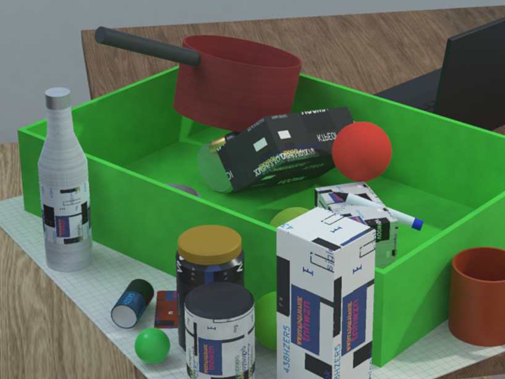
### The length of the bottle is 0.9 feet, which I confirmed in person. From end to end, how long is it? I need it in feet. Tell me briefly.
The overall length of the bottle works out to 0.9 feet.

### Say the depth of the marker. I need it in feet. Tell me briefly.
Measured from the camera, the marker is 6.7 feet away.

